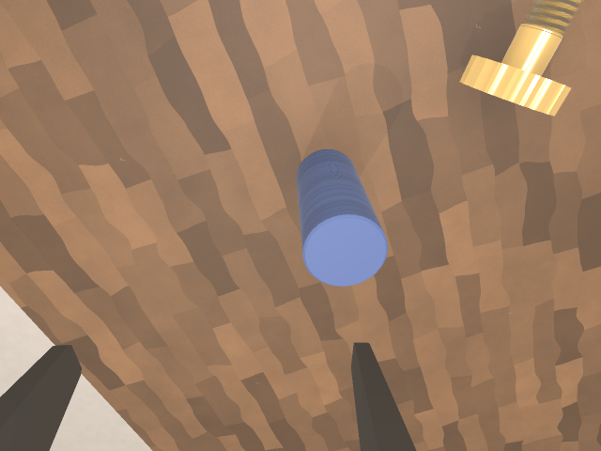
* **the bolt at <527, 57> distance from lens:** 18.2 cm
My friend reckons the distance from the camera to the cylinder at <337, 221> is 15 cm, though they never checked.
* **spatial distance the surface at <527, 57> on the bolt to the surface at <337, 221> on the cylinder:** 11.9 cm
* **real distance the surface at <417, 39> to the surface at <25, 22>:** 19.7 cm
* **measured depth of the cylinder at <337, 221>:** 16 cm
